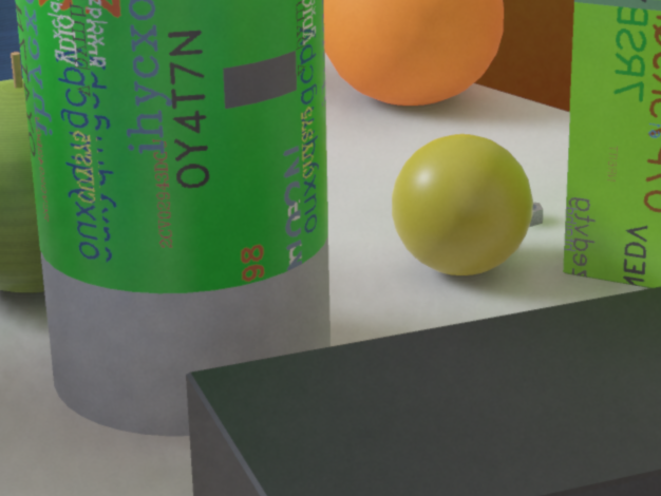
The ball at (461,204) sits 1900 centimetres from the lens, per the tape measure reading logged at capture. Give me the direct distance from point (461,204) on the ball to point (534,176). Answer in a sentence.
I'd say 10.7 centimetres.
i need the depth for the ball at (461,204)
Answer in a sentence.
Roughly 47.8 centimetres. The 1900 centimetres figure must have the wrong number or unit.
